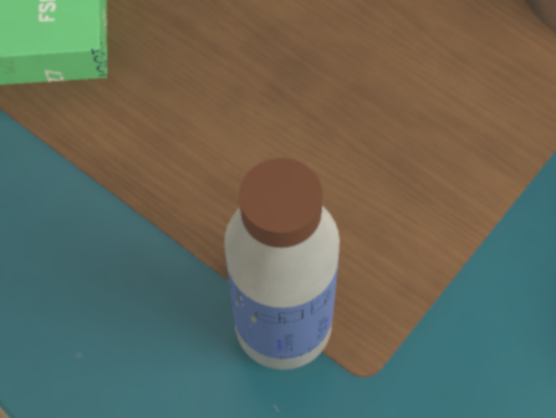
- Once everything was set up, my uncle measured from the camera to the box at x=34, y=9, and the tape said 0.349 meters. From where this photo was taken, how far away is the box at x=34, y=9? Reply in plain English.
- The camera is separated from the box at x=34, y=9 by 0.349 meters.
